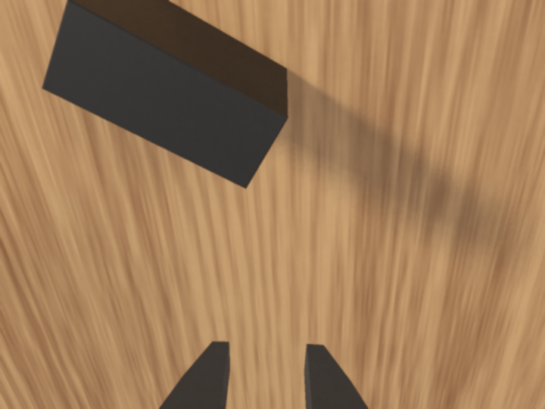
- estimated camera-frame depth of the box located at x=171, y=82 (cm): 18.4
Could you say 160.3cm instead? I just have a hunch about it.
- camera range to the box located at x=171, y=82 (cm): 18.4
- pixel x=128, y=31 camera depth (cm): 17.5
